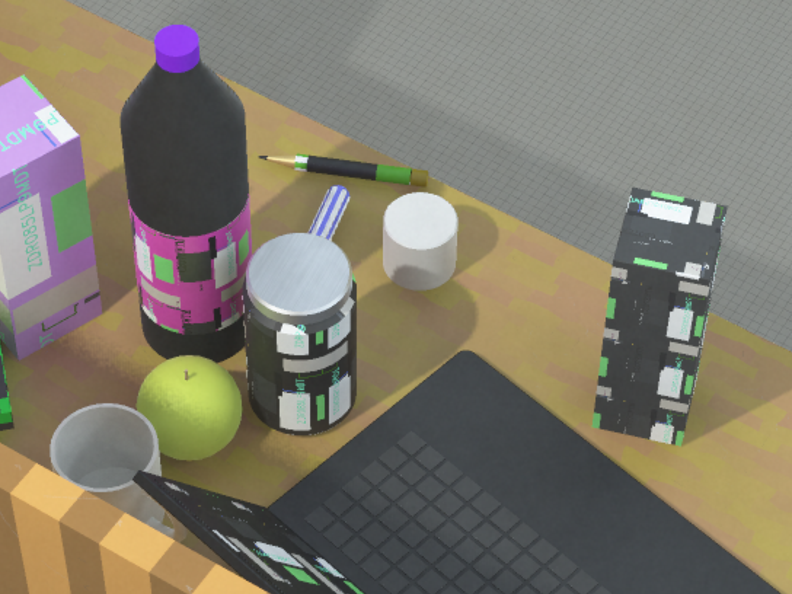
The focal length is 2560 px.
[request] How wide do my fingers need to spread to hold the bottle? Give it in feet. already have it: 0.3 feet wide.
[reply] 0.3 feet
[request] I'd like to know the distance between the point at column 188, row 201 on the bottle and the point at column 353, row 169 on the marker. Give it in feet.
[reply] Roughly 1 foot
